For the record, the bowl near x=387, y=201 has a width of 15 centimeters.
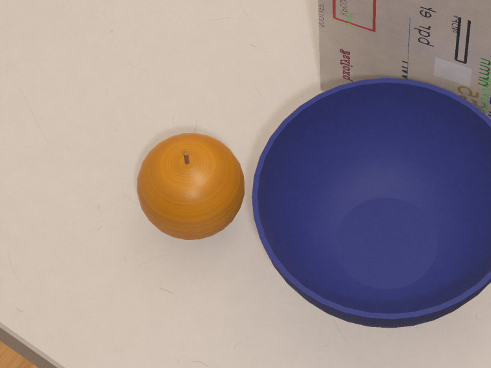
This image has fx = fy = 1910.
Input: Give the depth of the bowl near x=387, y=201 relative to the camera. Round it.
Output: 111 centimeters
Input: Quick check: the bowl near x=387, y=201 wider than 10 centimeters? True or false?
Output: true
